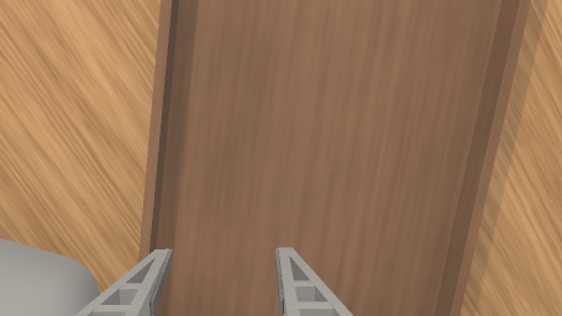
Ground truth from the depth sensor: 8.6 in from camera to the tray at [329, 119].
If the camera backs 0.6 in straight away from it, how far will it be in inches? 9.2
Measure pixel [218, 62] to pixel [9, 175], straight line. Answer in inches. 4.4
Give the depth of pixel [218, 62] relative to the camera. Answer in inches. 8.3
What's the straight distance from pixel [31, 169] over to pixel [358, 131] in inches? 5.9
